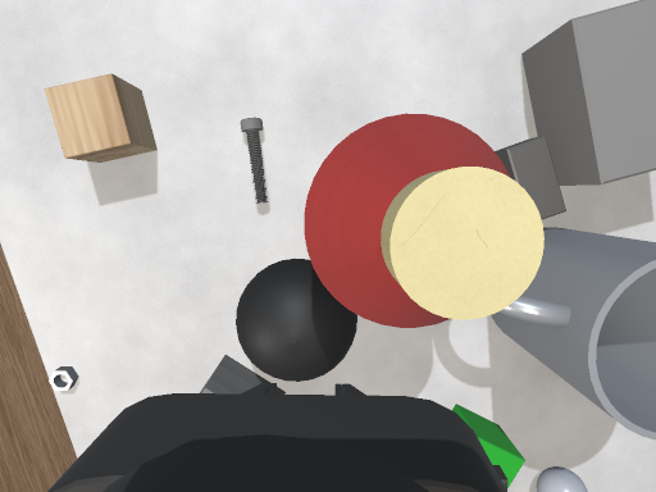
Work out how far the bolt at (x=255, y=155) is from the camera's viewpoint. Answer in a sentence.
The range from the camera to the bolt at (x=255, y=155) is 23.5 cm.
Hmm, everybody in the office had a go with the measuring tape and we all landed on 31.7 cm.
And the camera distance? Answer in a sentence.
Relative to the camera, the bolt at (x=255, y=155) sits at a depth of 31.7 cm.
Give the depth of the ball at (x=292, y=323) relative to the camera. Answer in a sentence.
The camera is separated from the ball at (x=292, y=323) by 25.9 cm.
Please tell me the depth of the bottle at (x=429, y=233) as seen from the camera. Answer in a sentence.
The bottle at (x=429, y=233) sits 10.8 cm from the camera.
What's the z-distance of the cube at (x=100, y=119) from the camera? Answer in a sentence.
The depth at the cube at (x=100, y=119) is 28 cm.
